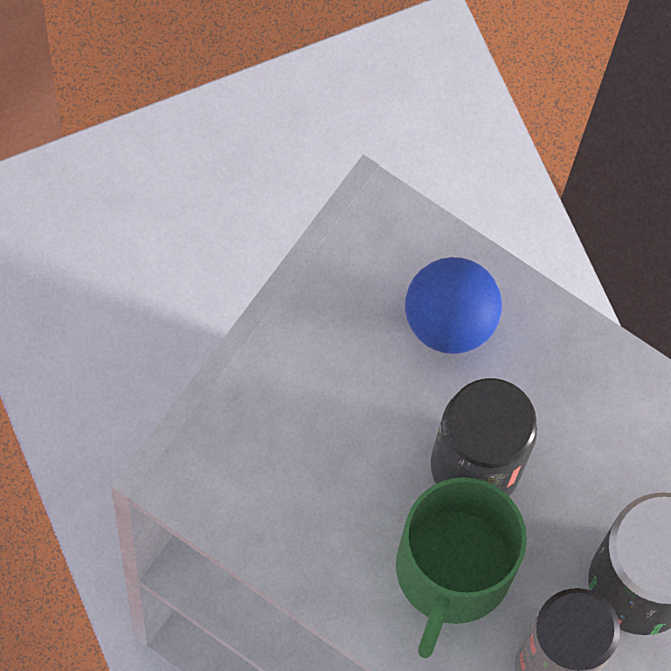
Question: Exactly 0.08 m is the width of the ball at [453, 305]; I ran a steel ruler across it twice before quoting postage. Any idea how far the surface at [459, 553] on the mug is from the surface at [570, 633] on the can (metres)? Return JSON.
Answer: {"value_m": 0.2}

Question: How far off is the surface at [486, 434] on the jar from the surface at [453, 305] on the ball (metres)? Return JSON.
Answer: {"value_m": 0.15}

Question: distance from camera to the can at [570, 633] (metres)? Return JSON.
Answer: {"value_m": 2.05}

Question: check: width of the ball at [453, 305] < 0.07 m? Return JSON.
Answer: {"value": false}

